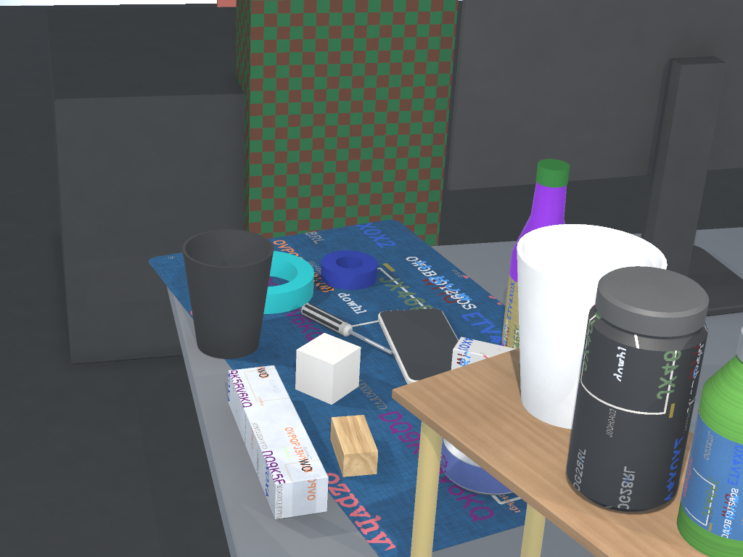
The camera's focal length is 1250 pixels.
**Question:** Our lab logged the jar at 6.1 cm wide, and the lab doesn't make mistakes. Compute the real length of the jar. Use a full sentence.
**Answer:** The longest visible dimension of the jar is 13.4 cm.

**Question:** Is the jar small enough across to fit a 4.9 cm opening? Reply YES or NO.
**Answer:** NO.

